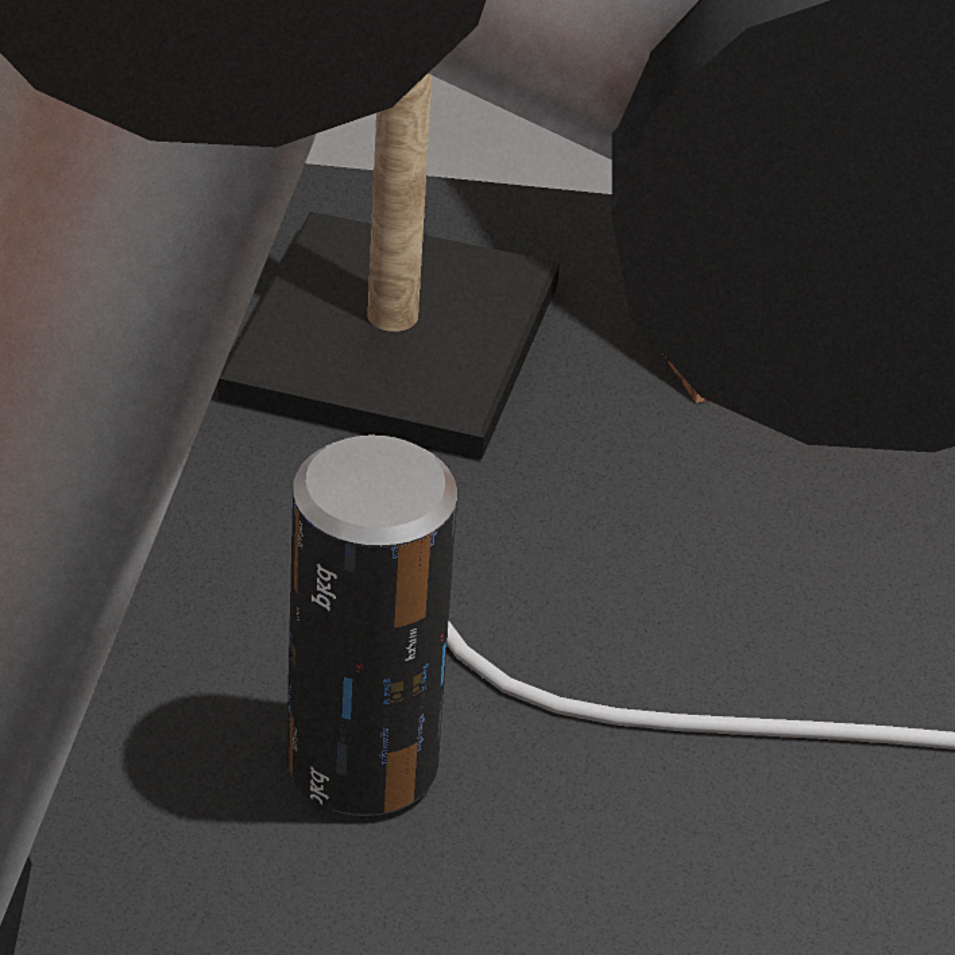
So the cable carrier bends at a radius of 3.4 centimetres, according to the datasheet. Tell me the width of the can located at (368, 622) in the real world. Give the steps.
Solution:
Depth ≈ 98.5 cm
Edges: (291, 623), (447, 628)
Apparent size = √((447 - 291)² + (628 - 623)²) = 156 px
Focal length ≈ 2990 px
True size = depth × apparent size / focal length = 98.5 × 156 / 2990 = 5.1 cm
